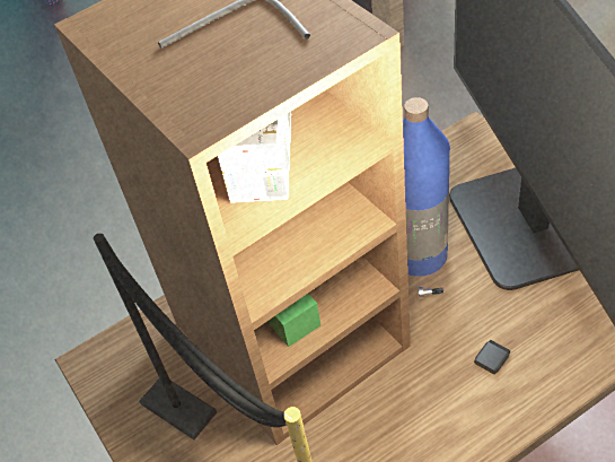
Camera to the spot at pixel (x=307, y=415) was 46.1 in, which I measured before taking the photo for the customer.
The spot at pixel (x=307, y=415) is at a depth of 46.1 in.
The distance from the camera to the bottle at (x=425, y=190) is 45.9 in.
